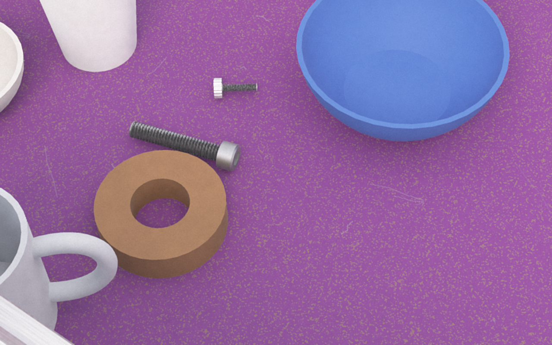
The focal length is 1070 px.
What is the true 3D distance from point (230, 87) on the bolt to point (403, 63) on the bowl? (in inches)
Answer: 4.1
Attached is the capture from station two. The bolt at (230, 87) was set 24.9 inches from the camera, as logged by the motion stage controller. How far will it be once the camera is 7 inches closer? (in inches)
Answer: 17.9
